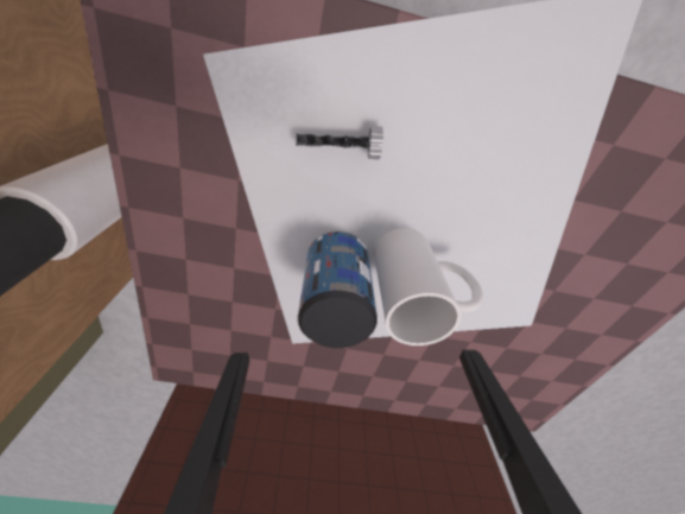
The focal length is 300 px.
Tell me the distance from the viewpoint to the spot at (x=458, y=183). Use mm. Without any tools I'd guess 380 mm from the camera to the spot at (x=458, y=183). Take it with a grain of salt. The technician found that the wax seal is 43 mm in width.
About 313mm
